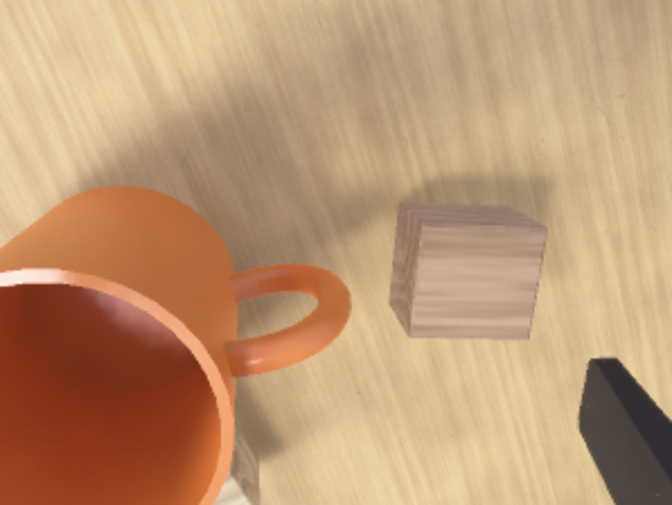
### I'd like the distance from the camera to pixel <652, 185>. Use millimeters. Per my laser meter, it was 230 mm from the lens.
230 mm

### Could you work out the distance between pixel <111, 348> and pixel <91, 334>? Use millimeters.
7 mm

